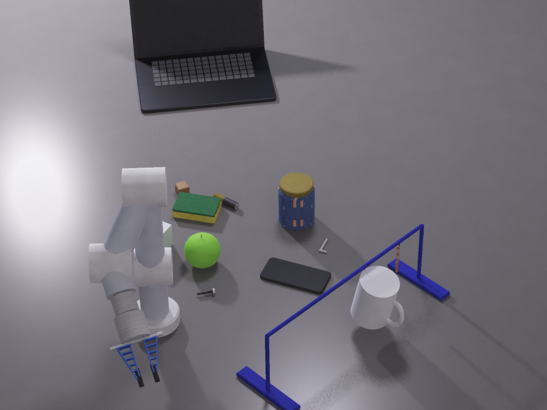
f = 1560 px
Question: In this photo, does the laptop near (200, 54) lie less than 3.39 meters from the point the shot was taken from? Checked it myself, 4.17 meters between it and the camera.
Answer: No

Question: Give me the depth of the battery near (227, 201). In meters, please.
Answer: Roughly 3.7 meters

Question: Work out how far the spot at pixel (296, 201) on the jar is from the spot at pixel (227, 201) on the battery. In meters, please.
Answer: Roughly 0.2 meters

